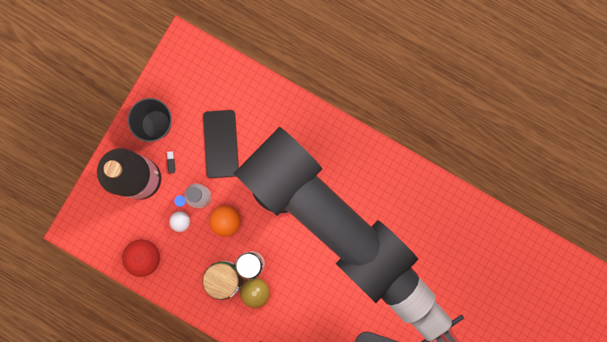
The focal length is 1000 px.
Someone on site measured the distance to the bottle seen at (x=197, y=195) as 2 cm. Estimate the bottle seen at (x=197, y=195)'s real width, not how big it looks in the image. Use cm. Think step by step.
2 cm can't be right, so I'll go by the picture.
Depth: about 199.9 cm
Opposite edges: (192, 206), (203, 185)
Size in the image = sqrt((203 - 192)^2 + (206 - 185)^2) = 24 px
True size = depth * size in the image / focal length = 199.9 * 24 / 1000 = 4.8 cm
